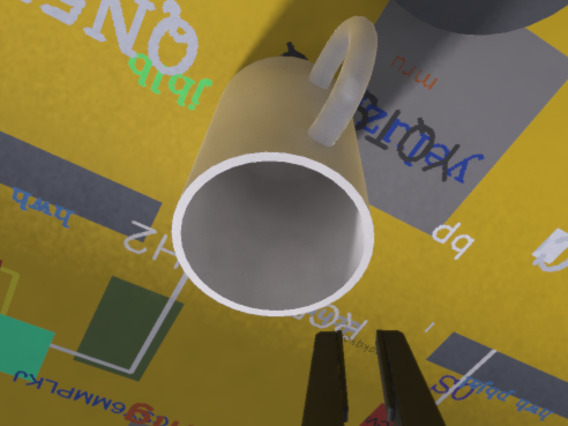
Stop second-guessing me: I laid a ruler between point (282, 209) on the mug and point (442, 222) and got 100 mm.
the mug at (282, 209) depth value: 251 mm
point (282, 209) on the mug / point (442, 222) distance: 100 mm
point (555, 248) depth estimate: 297 mm
